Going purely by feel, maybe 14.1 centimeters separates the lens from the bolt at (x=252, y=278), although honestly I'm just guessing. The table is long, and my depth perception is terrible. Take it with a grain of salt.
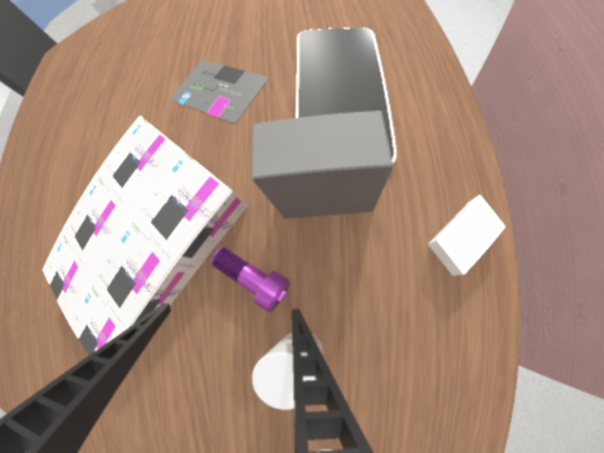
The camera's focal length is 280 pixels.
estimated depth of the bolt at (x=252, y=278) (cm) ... 16.6
